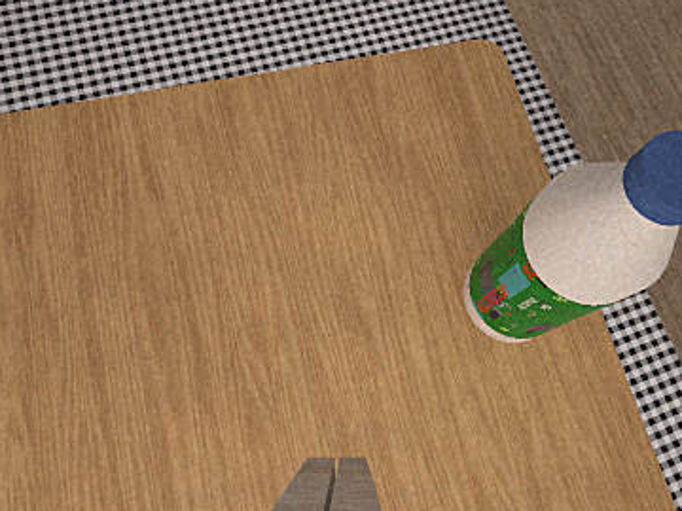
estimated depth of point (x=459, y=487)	12.8 inches
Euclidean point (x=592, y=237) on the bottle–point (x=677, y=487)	8.3 inches
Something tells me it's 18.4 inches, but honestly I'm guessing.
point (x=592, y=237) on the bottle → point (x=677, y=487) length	8.3 inches
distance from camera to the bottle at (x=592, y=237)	8.4 inches
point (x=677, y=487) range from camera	13 inches
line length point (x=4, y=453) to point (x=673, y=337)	46.9 inches
